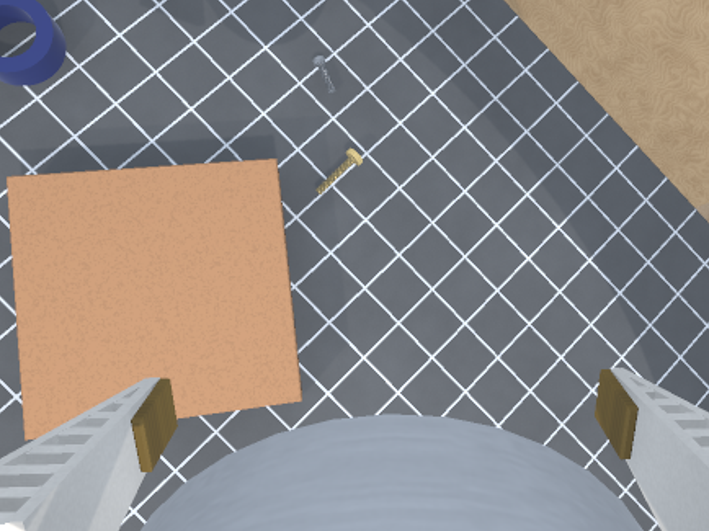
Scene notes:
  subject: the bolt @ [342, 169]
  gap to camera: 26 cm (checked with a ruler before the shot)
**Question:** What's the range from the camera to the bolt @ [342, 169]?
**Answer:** 26 cm.

